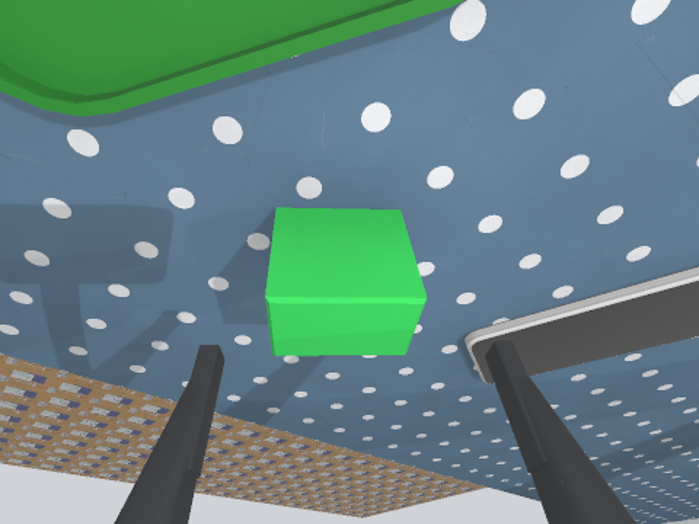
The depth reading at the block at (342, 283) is 13 centimeters.
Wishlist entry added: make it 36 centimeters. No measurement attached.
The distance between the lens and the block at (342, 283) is 13 centimeters.
